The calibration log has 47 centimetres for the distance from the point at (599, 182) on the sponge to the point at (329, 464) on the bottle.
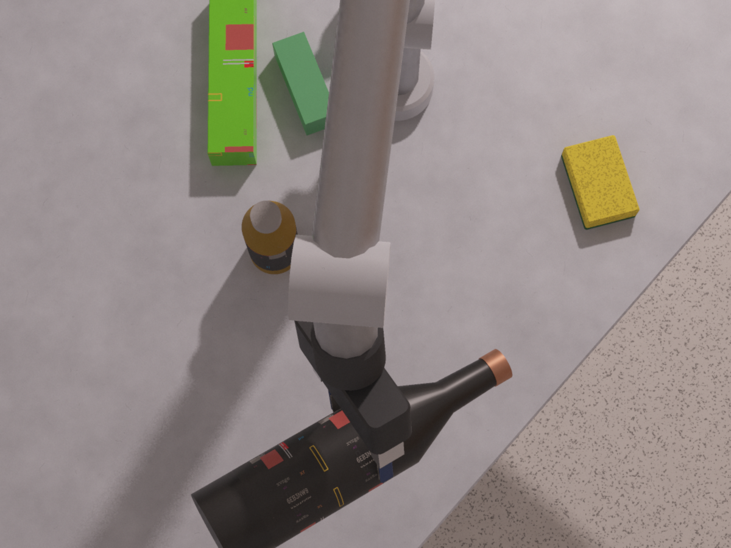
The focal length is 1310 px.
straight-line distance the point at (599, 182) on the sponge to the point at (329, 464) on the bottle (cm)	47
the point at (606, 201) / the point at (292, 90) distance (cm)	35
